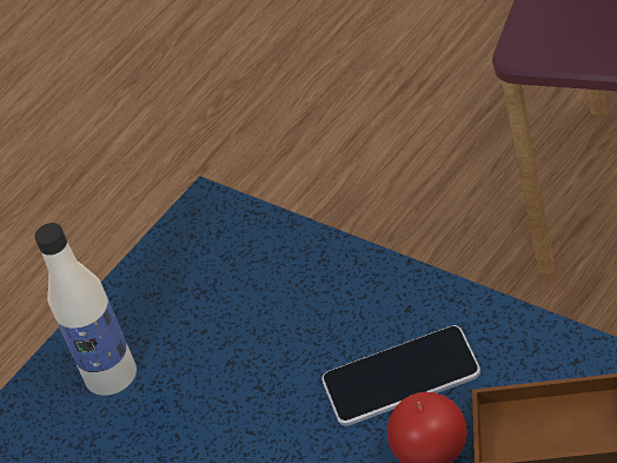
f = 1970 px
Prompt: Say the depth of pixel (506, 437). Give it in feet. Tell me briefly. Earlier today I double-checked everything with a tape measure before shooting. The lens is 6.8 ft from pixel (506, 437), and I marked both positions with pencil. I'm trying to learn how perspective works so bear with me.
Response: The camera is separated from pixel (506, 437) by 6.8 ft.

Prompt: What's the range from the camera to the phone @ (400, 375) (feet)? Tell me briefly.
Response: Along the camera's viewing axis, the phone @ (400, 375) is 7.1 ft out.

